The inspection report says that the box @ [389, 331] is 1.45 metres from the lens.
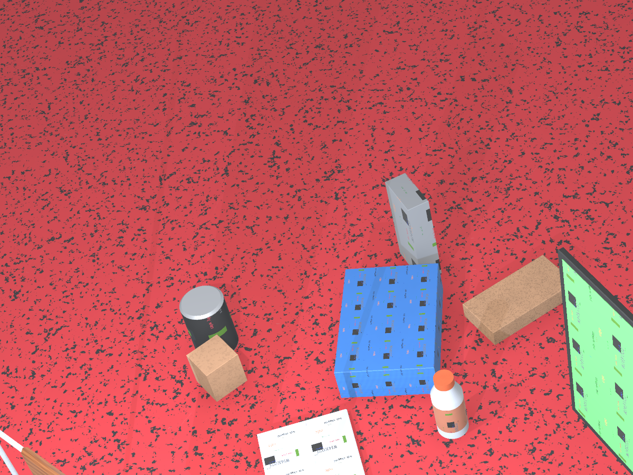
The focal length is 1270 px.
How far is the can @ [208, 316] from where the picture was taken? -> 1.48 metres
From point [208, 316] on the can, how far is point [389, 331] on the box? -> 0.21 metres
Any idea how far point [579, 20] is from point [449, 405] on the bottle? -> 0.76 metres
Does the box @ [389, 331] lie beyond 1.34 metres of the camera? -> Yes
